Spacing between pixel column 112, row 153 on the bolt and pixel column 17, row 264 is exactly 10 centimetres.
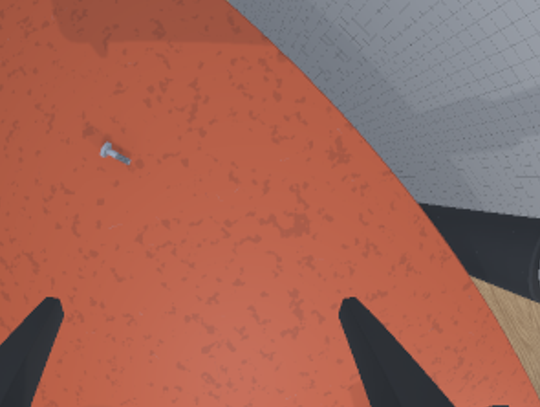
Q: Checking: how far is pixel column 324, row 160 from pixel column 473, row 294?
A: approx. 15.1 centimetres
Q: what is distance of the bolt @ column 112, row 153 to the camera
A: approx. 17.4 centimetres
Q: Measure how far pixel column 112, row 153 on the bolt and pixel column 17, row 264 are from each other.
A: 10 centimetres
